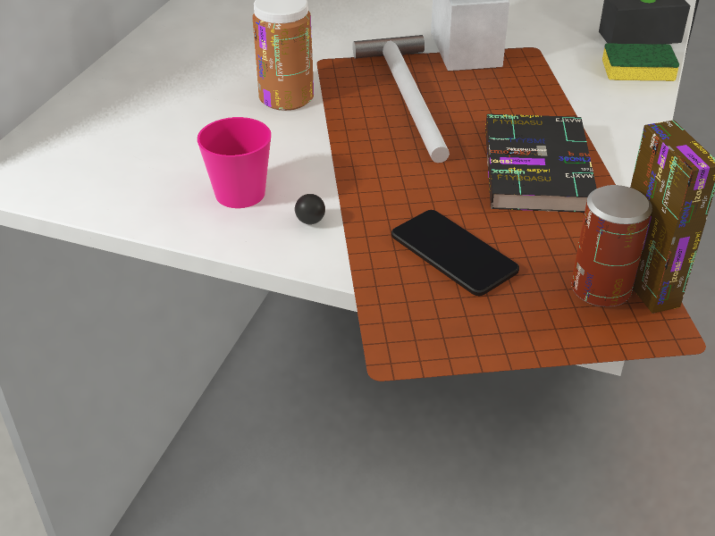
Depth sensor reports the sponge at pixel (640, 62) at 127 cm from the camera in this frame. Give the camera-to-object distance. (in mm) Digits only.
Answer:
1270
